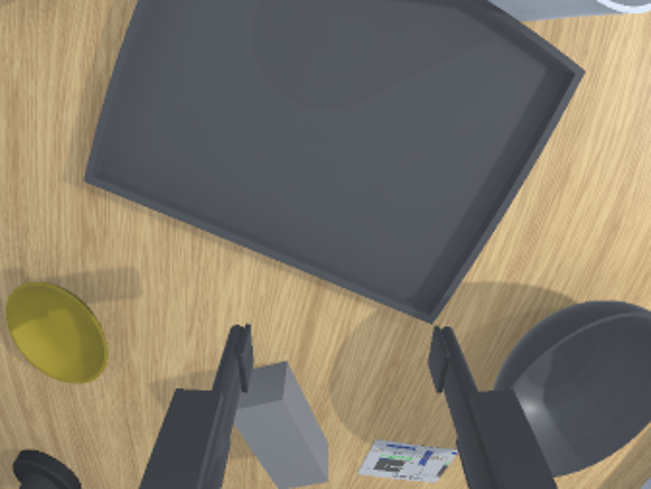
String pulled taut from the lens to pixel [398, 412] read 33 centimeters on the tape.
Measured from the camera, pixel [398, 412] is 33 centimeters away.
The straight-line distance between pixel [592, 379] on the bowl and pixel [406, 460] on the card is 18 centimeters.
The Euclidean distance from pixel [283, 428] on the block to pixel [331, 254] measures 12.5 centimeters.
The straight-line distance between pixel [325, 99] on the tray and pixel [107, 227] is 16.1 centimeters.
